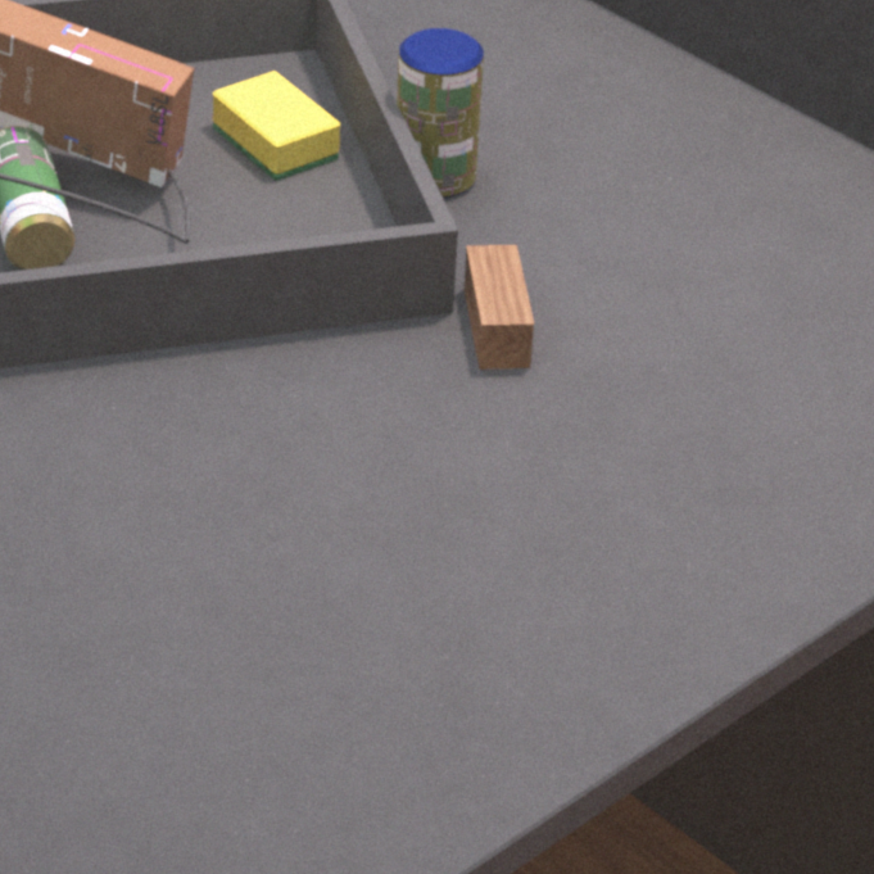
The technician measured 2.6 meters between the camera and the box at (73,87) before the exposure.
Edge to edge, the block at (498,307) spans 0.05 meters.
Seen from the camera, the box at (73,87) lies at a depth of 2.6 meters.
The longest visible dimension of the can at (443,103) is 0.13 meters.
